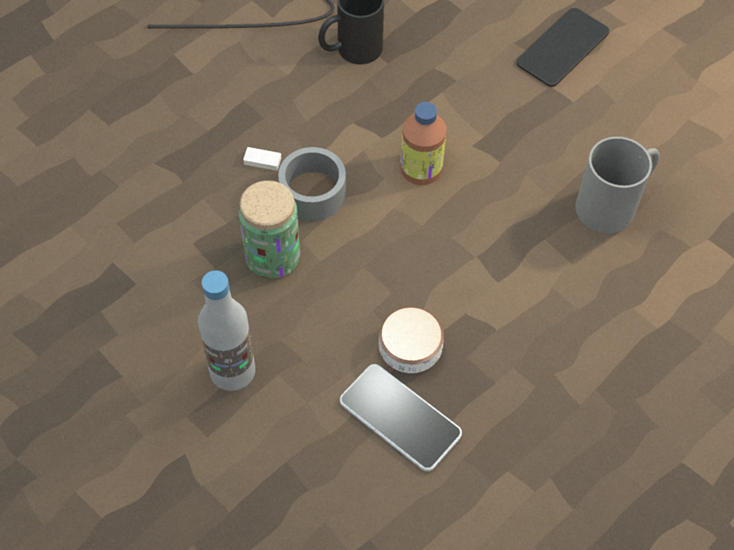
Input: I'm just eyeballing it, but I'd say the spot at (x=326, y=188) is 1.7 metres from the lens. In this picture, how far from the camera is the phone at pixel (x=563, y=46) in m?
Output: It's roughly 1.85 metres from the lens.
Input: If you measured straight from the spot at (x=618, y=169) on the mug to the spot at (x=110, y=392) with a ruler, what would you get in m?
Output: I get 0.76 metres.
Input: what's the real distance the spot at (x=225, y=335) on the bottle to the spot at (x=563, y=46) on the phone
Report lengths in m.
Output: Looks like 0.76 metres.
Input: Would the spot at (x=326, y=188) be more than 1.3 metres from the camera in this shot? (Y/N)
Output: Y
